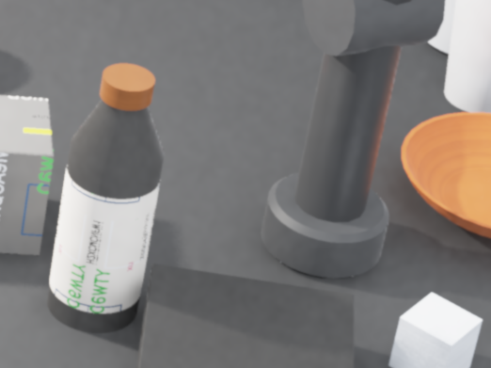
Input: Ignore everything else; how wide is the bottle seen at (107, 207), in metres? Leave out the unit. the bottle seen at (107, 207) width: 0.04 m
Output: 0.04
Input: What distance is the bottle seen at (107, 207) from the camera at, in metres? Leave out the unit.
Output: 0.99
